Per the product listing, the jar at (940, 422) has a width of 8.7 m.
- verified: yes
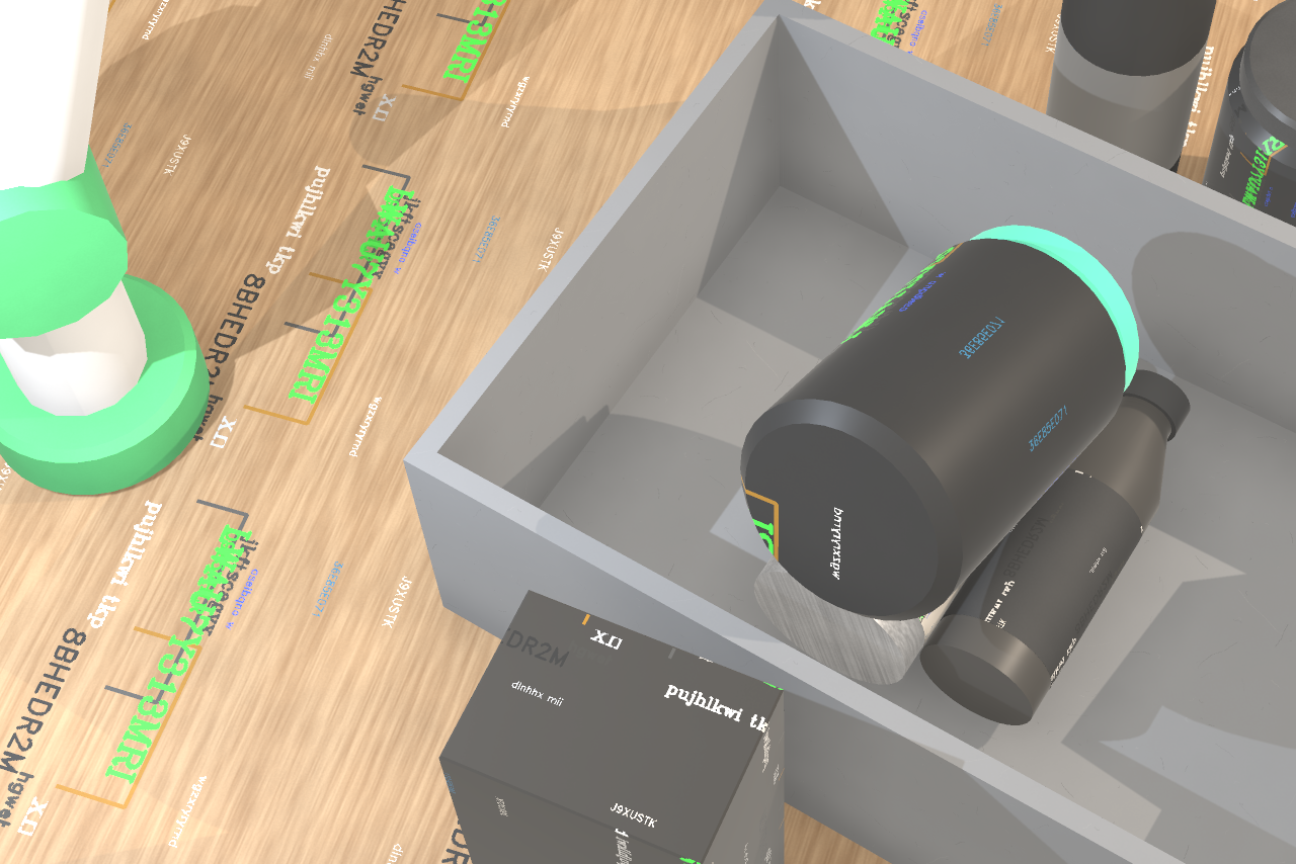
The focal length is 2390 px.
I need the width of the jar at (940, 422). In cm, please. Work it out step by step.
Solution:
8.7 m can't be right, so I'll go by the picture.
Distance ≈ 83.7 cm
Edges: (856, 330), (1032, 505)
Span in the image = √((1032 − 856)² + (505 − 330)²) = 248 px
Actual span = distance × span in the image ÷ focal length = 83.7 × 248 ÷ 2390 = 8.7 cm
